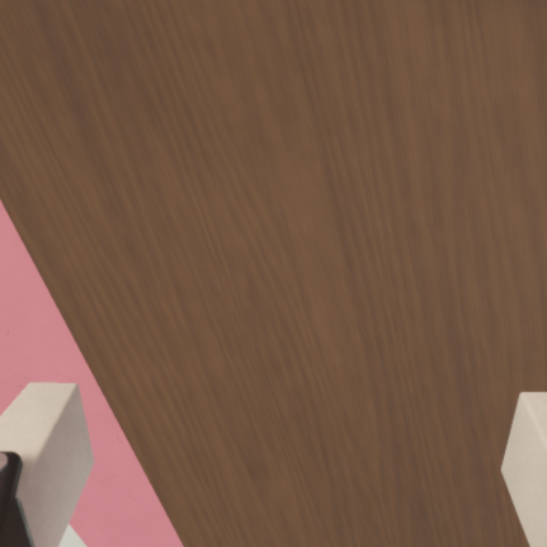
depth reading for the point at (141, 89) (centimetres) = 17.6
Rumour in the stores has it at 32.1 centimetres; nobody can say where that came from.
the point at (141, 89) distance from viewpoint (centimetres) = 17.6
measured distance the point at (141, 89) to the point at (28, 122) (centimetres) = 3.9
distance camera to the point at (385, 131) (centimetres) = 17.7
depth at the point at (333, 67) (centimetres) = 16.9
